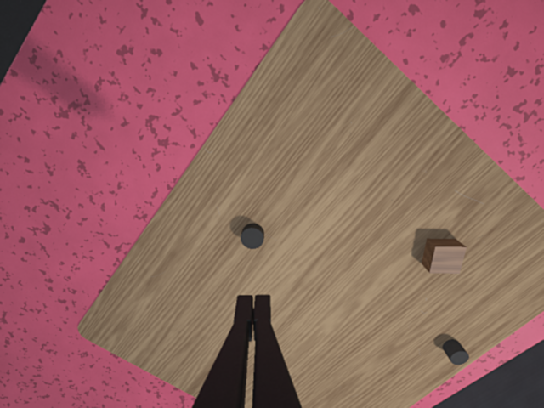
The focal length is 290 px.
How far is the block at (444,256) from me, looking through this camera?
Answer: Approximately 29.8 cm
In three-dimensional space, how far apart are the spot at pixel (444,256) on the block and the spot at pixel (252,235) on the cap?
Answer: Approximately 19.9 cm
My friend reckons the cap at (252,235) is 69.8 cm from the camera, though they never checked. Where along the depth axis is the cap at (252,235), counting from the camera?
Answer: Approximately 30 cm
